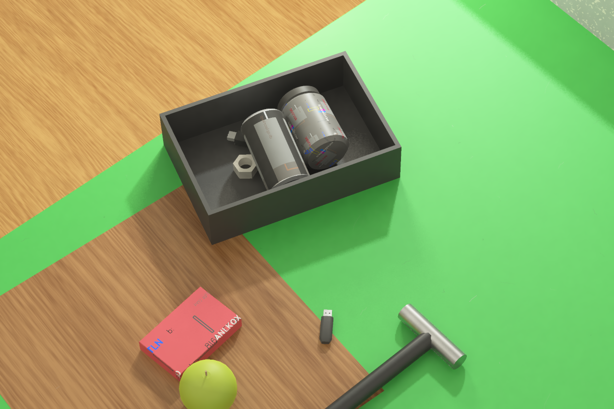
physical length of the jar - 0.13 m
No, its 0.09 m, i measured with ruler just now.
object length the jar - 0.09 m
